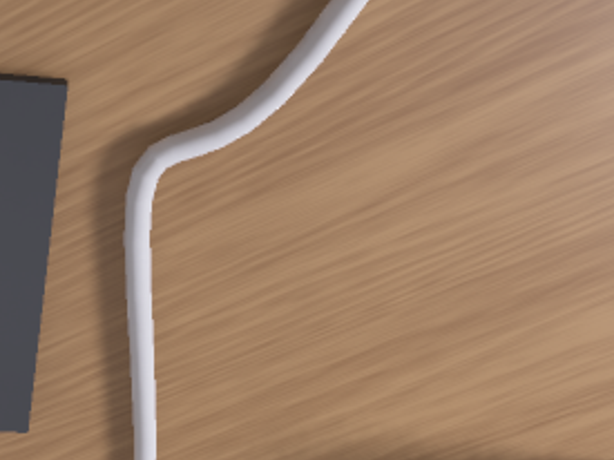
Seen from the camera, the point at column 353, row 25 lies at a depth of 19 cm.
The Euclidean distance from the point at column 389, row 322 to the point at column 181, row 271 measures 5 cm.
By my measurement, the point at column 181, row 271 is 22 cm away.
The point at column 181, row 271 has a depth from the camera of 22 cm.
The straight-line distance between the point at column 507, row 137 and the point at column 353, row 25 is 4 cm.
